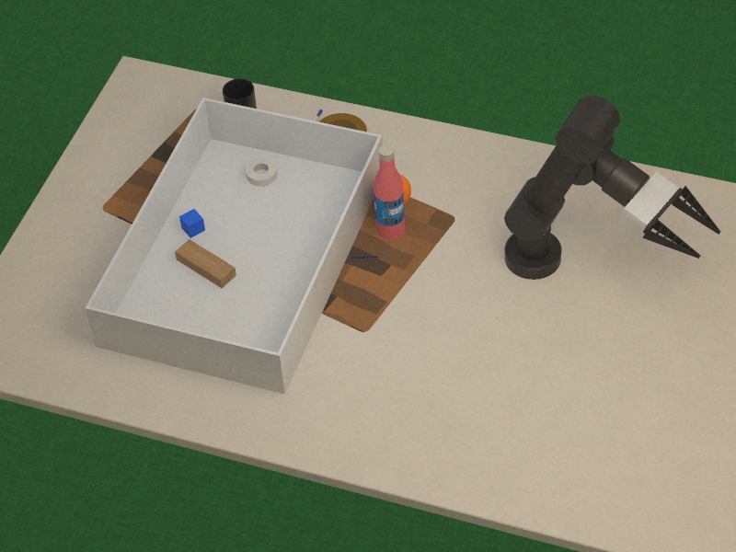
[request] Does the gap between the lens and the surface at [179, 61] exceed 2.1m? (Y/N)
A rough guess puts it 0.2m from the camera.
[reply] Y
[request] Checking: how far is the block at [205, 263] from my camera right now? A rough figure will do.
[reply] 3.6m
